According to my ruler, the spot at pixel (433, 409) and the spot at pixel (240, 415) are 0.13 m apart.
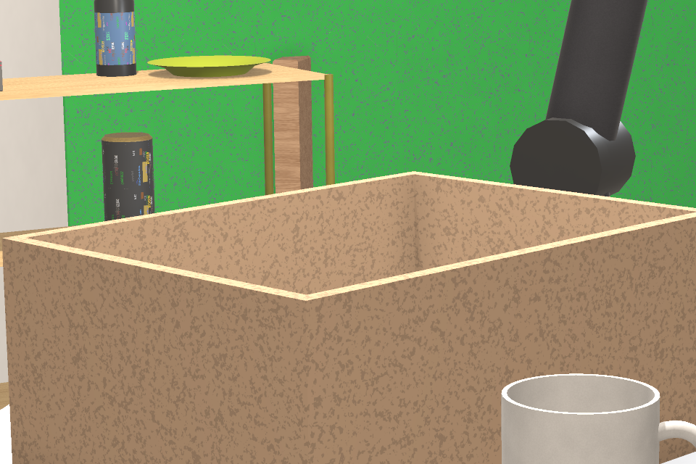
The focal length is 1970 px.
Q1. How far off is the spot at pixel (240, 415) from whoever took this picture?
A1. Depth: 1.269 m.

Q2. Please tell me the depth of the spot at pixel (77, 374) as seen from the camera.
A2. Depth: 1.394 m.

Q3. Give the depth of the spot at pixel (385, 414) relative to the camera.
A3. 1.271 m from the camera.

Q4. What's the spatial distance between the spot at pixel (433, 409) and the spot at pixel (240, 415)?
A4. The stated value is 0.13 m.

